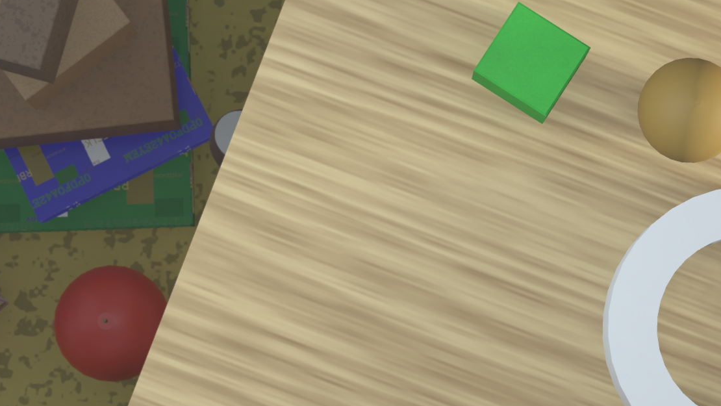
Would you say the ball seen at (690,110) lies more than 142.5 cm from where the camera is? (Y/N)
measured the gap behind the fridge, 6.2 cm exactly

N

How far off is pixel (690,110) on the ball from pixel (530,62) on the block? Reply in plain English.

A string stretched from pixel (530,62) on the block to pixel (690,110) on the ball would measure 6.9 cm.

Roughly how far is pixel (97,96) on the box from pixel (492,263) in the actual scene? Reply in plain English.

Measured in 3D, the distance from pixel (97,96) on the box to pixel (492,263) is 59.1 cm.

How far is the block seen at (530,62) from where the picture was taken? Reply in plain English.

The z-distance from the camera to the block seen at (530,62) is 91.8 cm.

